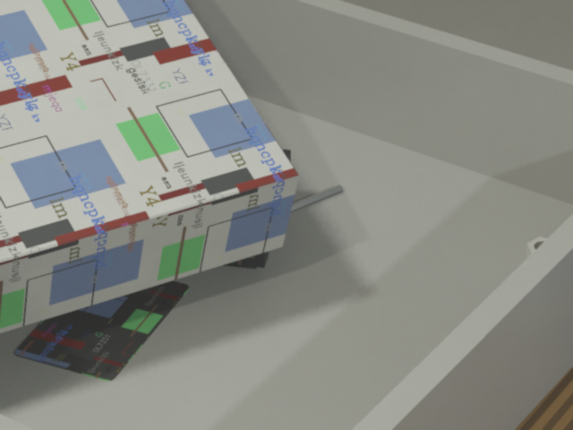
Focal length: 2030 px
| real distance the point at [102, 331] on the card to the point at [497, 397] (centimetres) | 20.6 |
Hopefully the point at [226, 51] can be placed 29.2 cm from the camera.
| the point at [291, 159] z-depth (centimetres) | 113.1 |
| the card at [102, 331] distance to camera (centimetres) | 99.5 |
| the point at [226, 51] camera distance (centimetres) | 118.5 |
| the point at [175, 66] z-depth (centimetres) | 100.5 |
